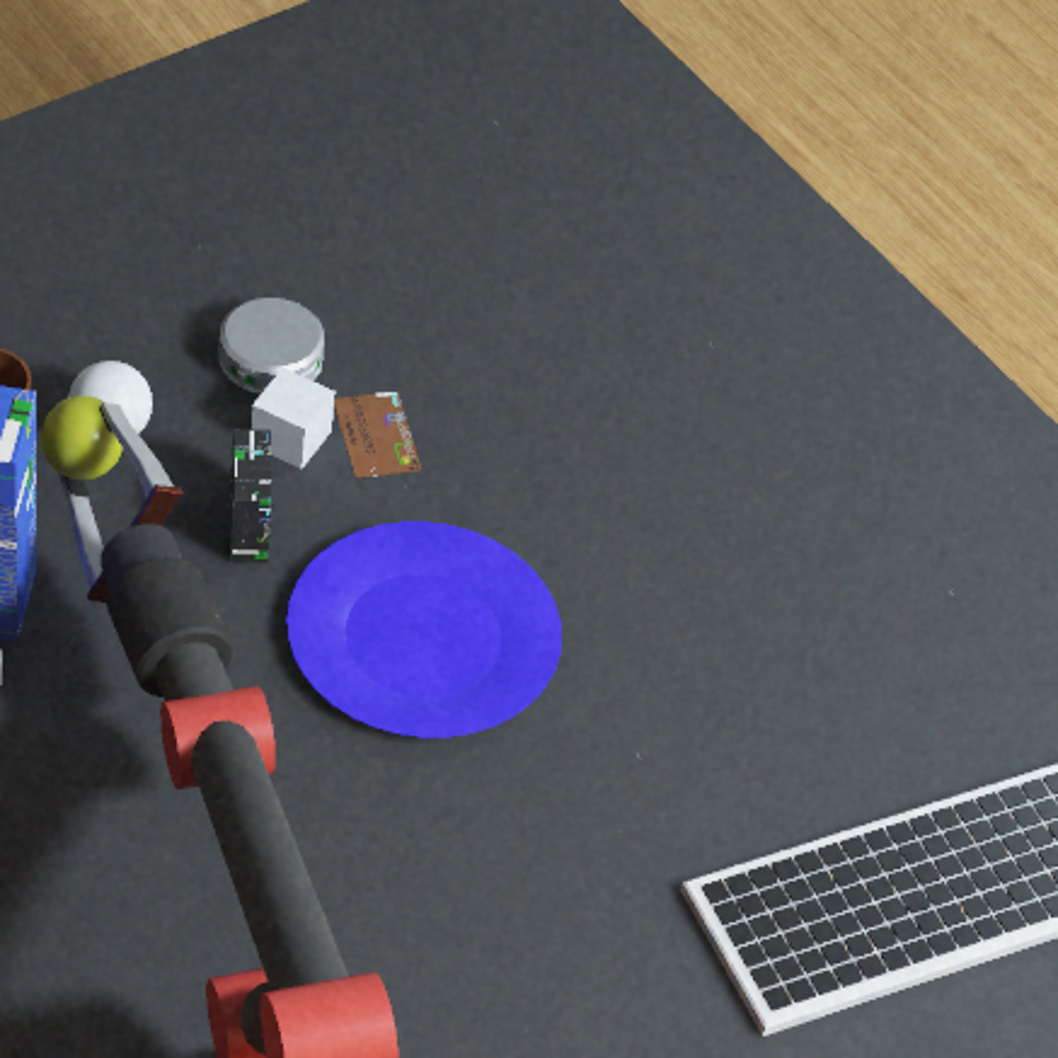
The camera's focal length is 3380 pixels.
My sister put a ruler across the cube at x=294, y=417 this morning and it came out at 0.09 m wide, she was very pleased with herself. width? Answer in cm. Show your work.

Actual size ≈ 9.0 cm, as given
There's nothing to calculate: the width is 9.0 cm.
